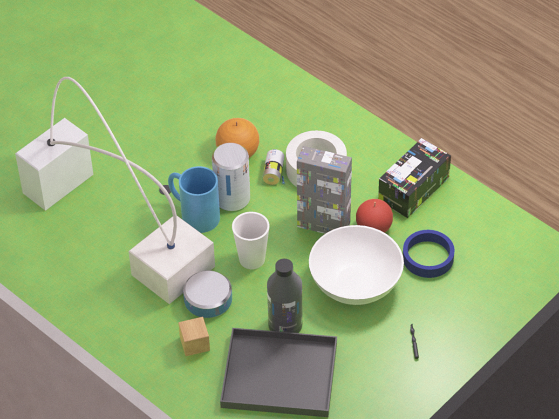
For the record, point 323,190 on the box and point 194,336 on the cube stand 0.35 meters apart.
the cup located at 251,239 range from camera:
3.16 meters
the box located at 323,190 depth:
3.11 meters
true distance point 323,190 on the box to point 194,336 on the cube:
0.35 meters
